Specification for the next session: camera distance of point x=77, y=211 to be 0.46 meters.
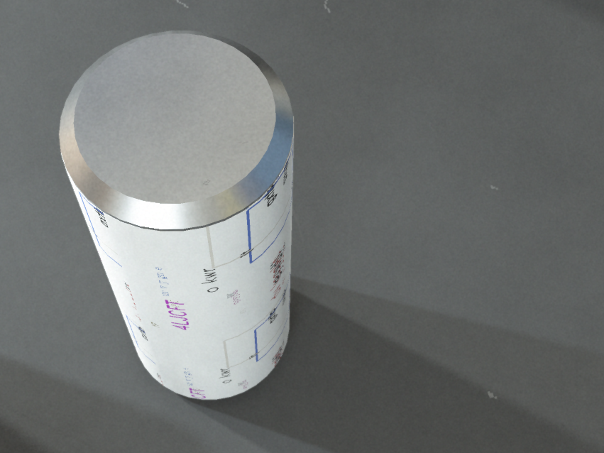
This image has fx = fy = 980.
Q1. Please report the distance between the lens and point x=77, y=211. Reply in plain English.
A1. Approximately 0.36 meters.

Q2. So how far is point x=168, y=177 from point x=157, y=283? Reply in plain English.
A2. Approximately 0.04 meters.

